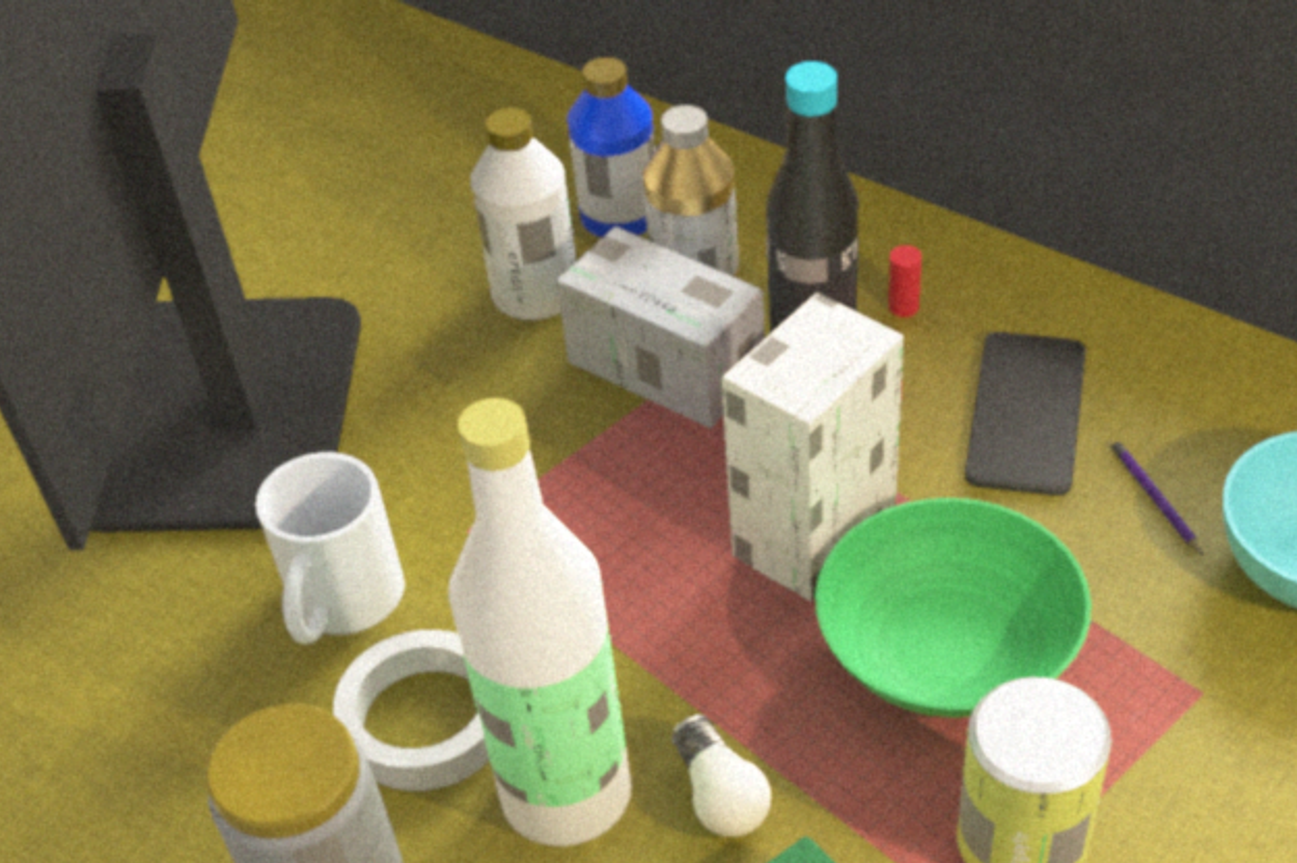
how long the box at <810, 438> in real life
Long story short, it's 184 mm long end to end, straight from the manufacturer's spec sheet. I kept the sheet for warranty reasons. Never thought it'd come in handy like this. 184 mm
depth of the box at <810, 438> 1042 mm
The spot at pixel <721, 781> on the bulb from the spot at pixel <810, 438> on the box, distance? 201 mm
